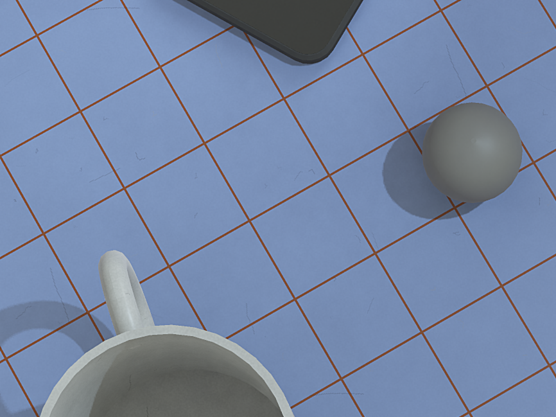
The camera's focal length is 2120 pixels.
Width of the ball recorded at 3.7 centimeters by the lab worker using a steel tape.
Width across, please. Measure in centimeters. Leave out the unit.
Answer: 3.7
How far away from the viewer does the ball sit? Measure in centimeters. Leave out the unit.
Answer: 78.5
